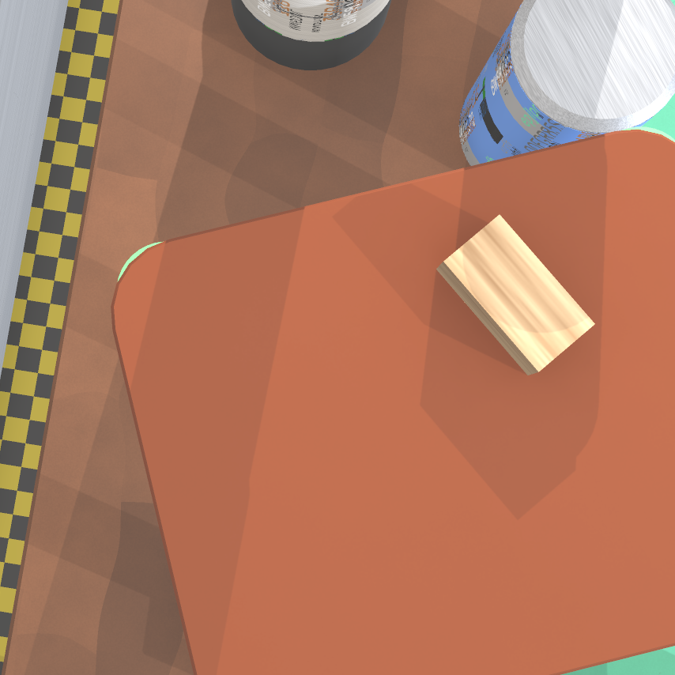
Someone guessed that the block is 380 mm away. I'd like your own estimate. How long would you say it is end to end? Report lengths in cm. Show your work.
Distance ≈ 34.6 cm
Edge pixels: (467, 241), (562, 350)
Size in pixels = √((562 - 467)² + (350 - 241)²) = 145 px
Focal length ≈ 1230 px
Real size = distance × size in pixels / focal length = 34.6 × 145 / 1230 = 4.1 cm
